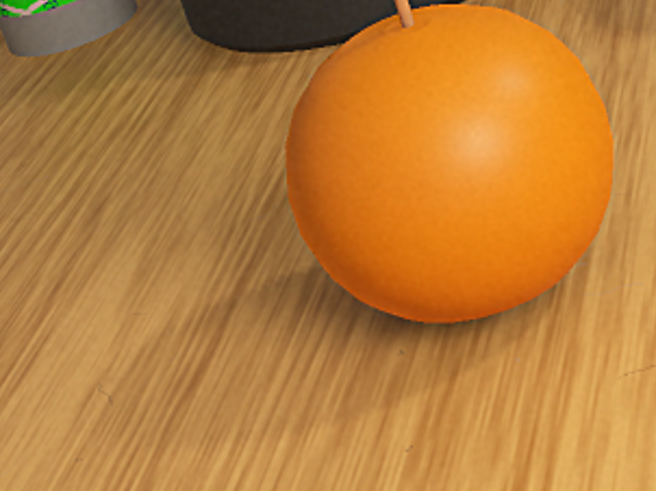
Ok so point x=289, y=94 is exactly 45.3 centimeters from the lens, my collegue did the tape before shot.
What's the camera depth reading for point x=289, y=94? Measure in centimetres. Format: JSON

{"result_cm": 45.3}

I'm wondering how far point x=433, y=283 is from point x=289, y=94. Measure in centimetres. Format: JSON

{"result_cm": 15.6}

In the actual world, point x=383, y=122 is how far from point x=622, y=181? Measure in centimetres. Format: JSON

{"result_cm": 7.6}

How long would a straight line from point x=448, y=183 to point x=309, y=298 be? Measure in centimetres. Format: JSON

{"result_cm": 6.5}

